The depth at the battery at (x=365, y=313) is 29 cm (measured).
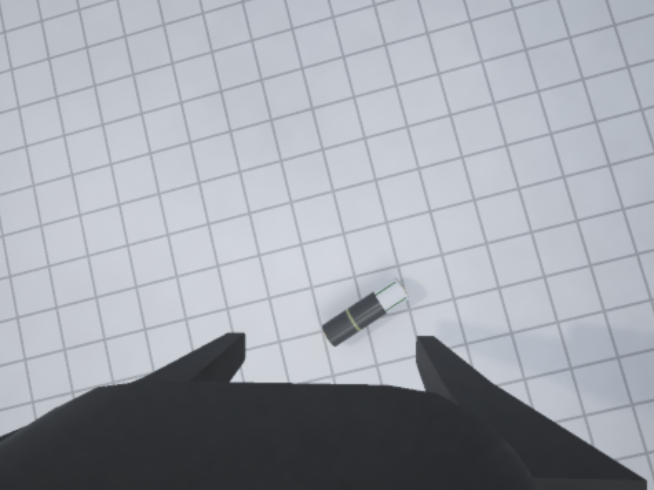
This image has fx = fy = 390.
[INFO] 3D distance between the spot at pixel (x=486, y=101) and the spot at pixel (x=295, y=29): 17 cm
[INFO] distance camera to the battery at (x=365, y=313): 29 cm
